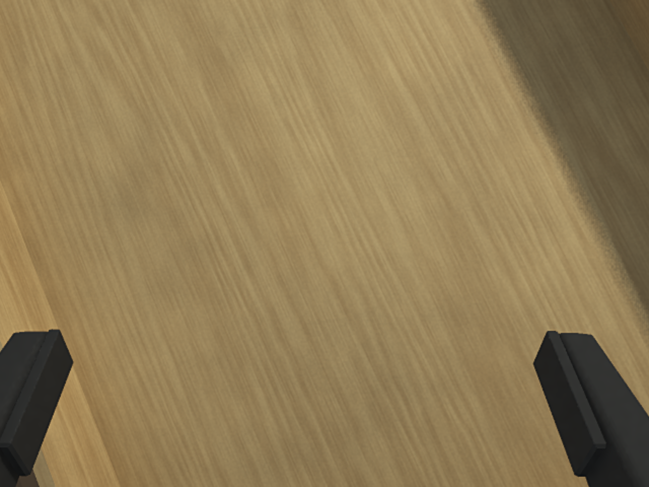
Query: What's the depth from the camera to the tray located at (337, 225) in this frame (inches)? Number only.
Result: 6.5
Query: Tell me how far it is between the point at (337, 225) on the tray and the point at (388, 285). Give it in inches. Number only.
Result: 0.9
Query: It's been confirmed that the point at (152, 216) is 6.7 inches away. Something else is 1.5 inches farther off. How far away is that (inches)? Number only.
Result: 8.2
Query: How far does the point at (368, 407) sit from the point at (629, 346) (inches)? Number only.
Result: 2.8
